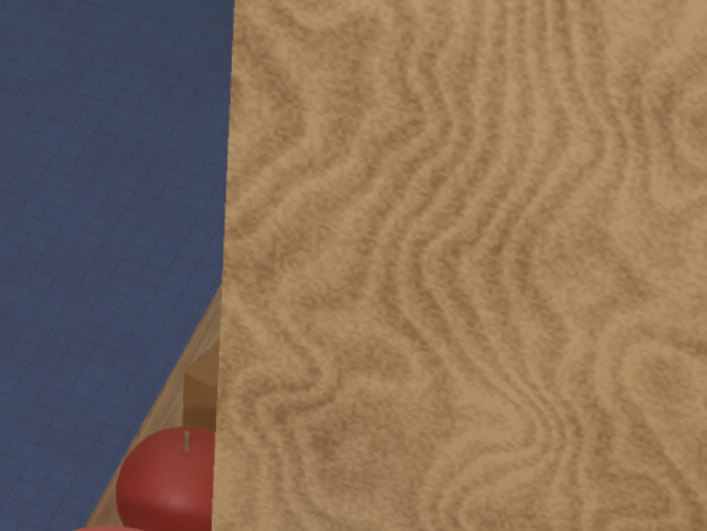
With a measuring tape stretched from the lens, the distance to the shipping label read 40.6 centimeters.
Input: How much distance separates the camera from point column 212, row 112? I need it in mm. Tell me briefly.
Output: Looks like 2972 mm.
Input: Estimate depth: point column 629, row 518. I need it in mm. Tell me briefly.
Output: About 1252 mm.
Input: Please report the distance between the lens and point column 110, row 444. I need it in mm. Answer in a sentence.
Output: It's about 2673 mm away.
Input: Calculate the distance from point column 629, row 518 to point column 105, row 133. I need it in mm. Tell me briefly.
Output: Straight line: 1731 mm.
